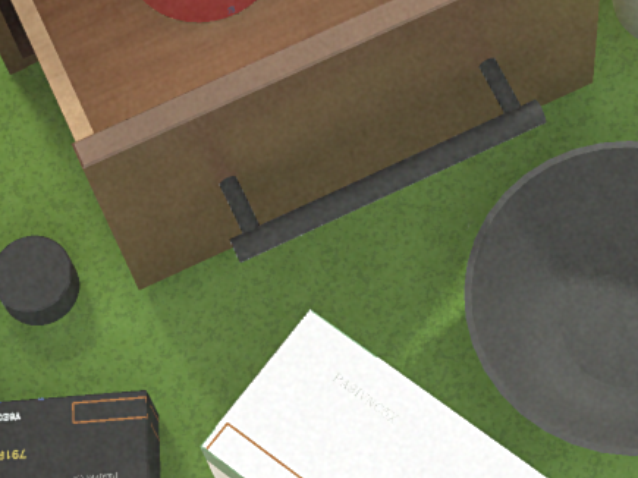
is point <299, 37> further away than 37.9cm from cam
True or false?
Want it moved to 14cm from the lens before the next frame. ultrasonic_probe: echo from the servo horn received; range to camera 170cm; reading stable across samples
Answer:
True.
